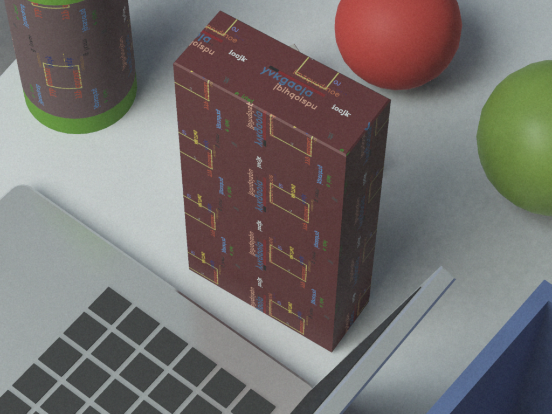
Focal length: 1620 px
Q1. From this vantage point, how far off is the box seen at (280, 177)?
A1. 733 millimetres.

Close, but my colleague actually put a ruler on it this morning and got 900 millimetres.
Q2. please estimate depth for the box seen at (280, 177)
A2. 900 millimetres.

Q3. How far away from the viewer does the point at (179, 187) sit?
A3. 1096 millimetres.

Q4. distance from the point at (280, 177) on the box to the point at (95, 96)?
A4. 233 millimetres.

